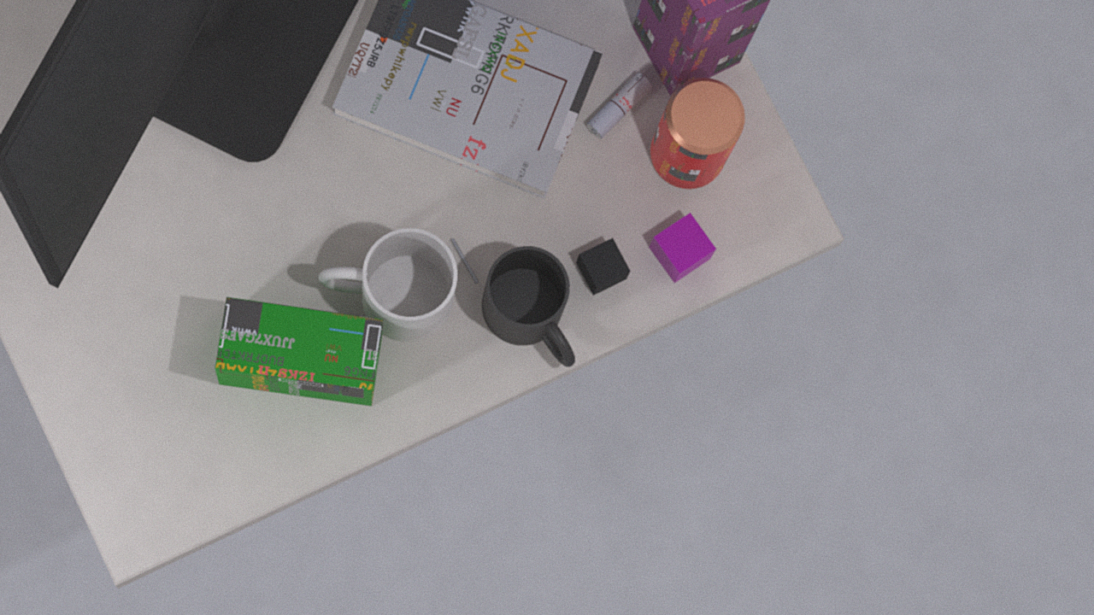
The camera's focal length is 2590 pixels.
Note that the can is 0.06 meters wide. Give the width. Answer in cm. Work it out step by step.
Actual span = 6.0 cm (given)
There's nothing to calculate: the width is 6.0 cm.
